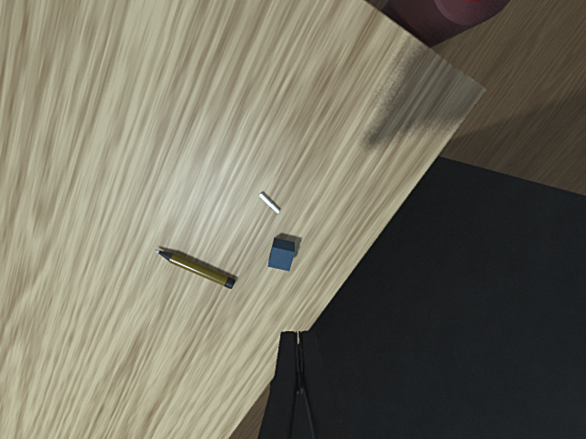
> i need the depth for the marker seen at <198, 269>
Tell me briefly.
Its depth is about 38 cm.
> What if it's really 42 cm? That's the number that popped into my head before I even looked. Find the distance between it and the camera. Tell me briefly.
38 cm.
